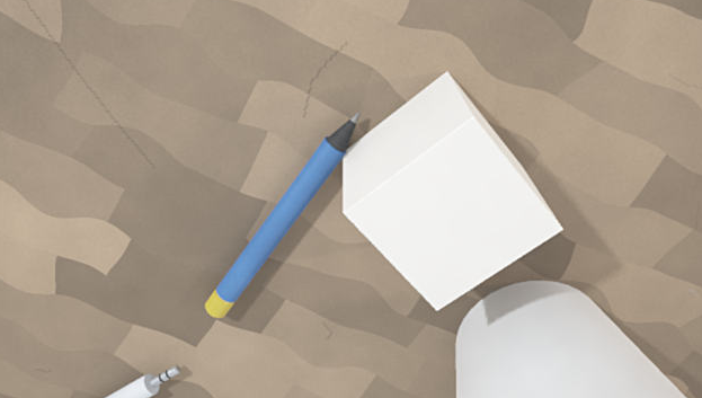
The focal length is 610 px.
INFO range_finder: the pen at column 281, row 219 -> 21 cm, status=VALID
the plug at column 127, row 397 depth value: 24.7 cm
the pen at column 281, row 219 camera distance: 21 cm
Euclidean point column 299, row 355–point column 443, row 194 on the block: 11.4 cm
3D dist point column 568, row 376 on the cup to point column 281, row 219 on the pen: 10.2 cm
